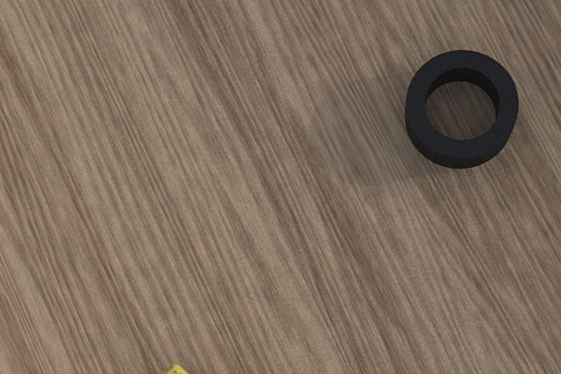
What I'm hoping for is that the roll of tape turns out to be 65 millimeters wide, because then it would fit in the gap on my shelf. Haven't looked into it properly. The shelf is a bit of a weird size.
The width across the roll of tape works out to 48 millimeters.
